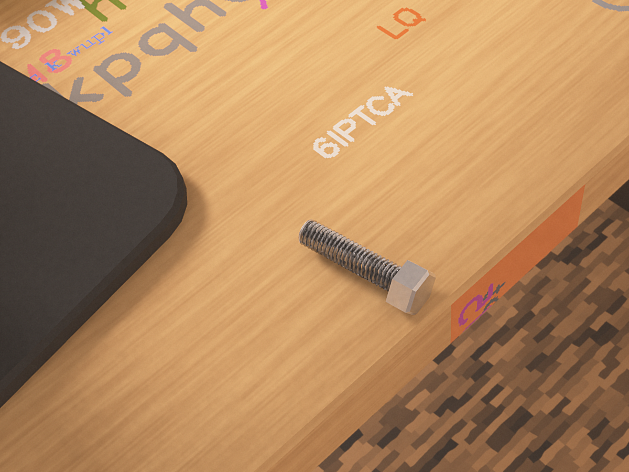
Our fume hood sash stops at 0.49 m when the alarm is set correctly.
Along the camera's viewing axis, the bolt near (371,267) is 0.324 m out.
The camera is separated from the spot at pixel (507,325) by 1.366 m.
